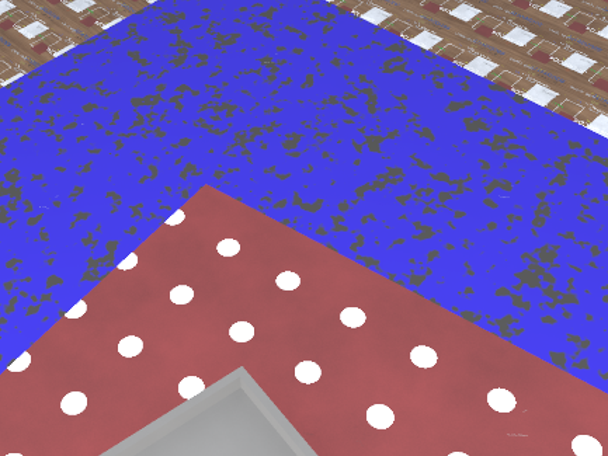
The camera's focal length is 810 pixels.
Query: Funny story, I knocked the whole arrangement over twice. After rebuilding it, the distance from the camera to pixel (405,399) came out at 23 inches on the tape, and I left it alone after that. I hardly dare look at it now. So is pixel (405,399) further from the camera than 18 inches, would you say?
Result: Yes
